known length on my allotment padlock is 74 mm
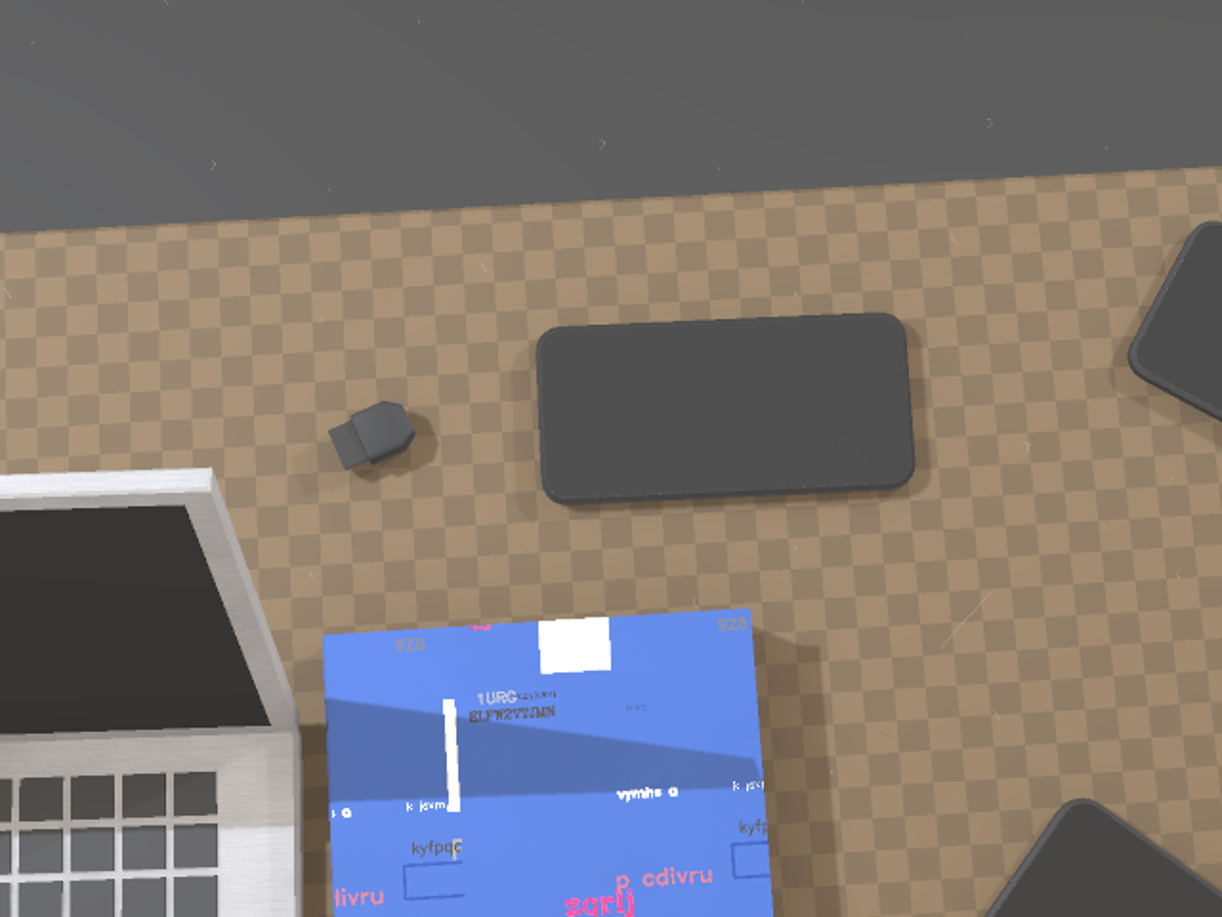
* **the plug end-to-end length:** 30 mm
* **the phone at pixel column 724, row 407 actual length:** 143 mm
